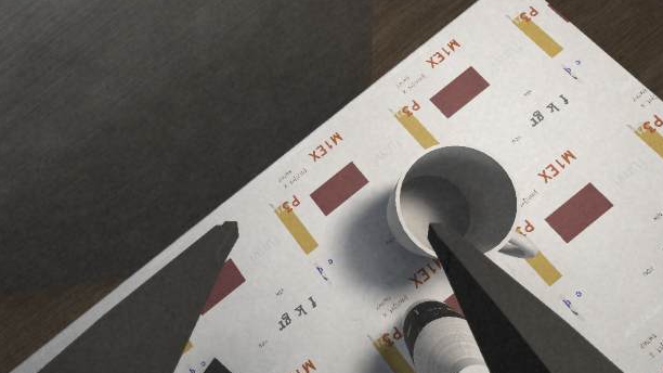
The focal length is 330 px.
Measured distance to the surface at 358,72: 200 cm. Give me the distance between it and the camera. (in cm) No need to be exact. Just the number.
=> 200
